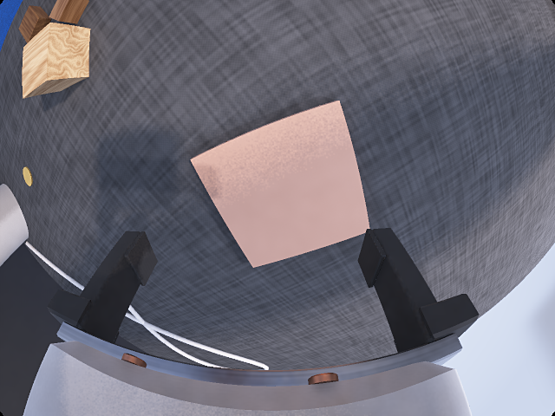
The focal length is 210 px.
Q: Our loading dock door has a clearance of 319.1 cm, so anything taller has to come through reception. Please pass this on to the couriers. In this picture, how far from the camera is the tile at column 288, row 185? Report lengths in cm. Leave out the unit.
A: 11.4
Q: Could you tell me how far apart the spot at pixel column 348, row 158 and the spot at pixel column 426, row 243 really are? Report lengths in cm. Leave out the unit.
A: 10.7
